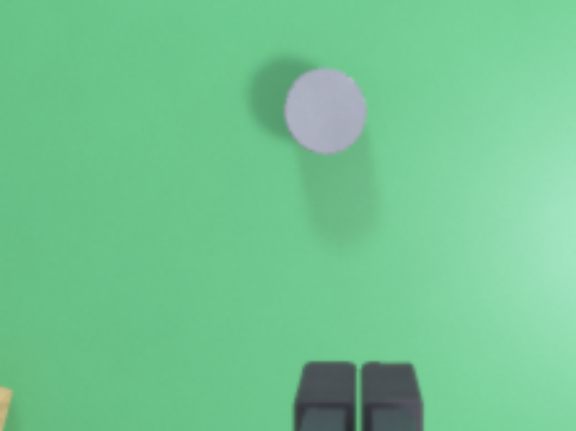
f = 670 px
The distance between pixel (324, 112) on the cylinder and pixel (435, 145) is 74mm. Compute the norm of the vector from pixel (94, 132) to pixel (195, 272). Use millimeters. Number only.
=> 96
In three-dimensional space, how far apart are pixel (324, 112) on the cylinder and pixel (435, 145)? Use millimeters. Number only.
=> 74
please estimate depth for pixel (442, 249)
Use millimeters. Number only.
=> 397
